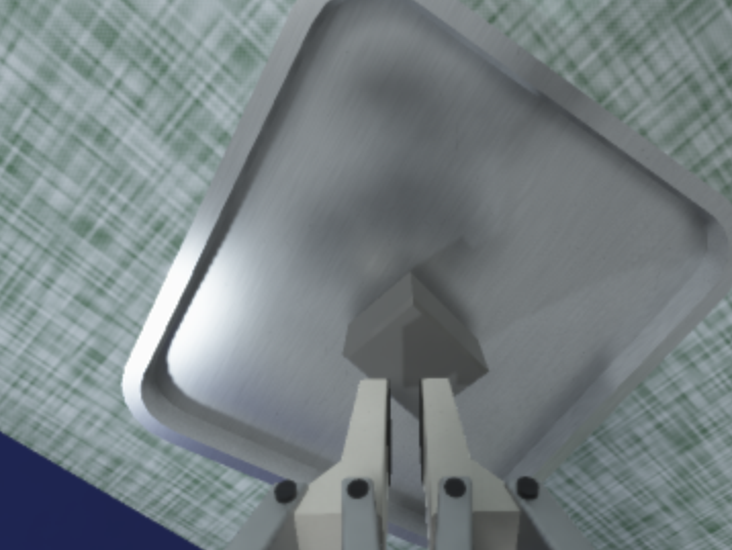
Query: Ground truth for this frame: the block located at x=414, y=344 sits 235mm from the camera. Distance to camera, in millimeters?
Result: 235mm
